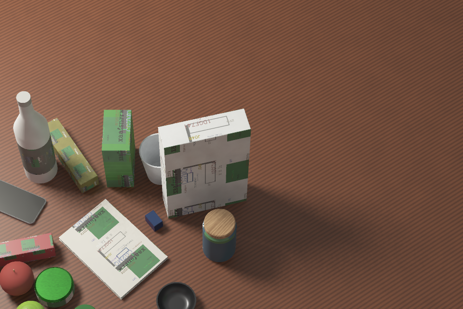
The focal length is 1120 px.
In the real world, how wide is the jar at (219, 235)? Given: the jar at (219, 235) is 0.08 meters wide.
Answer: 0.08 meters
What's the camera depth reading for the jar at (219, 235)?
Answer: 2.66 meters
